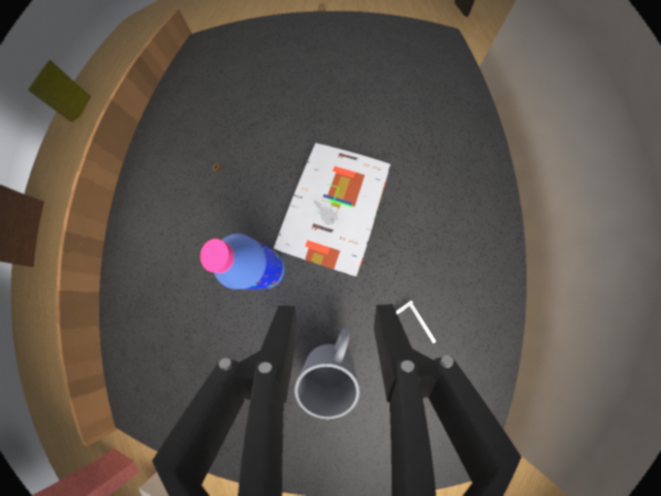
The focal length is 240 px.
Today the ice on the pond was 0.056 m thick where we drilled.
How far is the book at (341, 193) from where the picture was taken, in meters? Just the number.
0.363
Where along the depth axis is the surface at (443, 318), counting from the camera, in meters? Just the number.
0.341
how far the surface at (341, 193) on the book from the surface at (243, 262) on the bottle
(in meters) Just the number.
0.196
